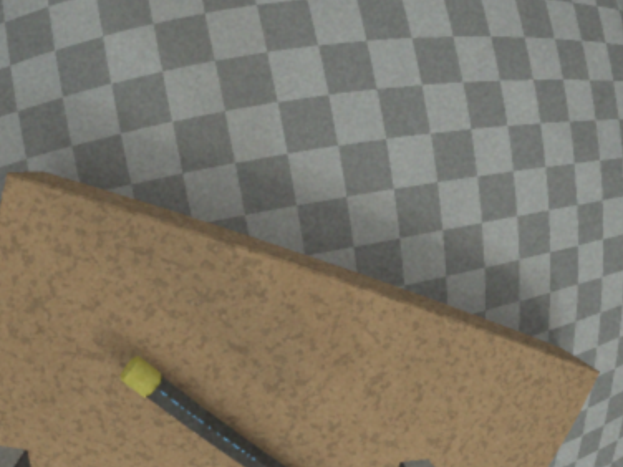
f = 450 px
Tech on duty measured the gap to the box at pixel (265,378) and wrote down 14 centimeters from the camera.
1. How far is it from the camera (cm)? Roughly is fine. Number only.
14
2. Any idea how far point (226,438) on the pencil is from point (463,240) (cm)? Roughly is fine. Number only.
12
